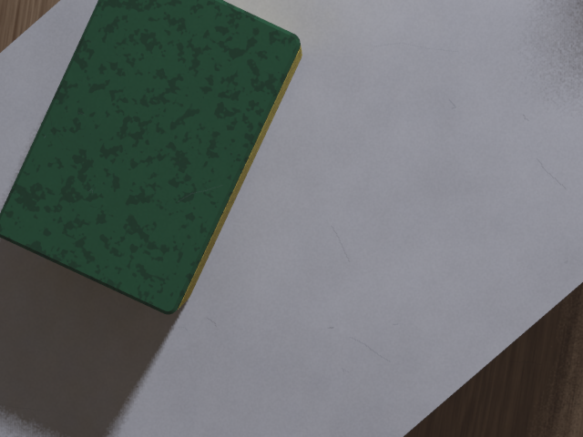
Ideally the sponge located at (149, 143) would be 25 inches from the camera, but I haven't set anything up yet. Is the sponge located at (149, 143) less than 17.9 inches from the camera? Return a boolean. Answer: true
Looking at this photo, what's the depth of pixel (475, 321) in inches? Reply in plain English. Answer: 16.4 inches from the camera.
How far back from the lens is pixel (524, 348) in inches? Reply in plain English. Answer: Looks like 23.8 inches.
